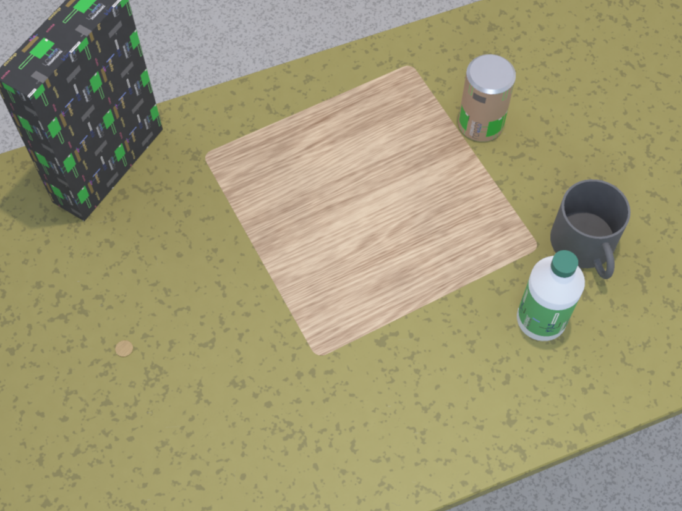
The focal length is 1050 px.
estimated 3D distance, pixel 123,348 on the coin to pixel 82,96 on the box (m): 0.32
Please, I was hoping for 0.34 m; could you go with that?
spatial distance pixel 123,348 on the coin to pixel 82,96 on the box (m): 0.32
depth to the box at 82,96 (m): 1.28
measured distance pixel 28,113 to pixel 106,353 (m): 0.32
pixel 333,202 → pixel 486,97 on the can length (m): 0.25
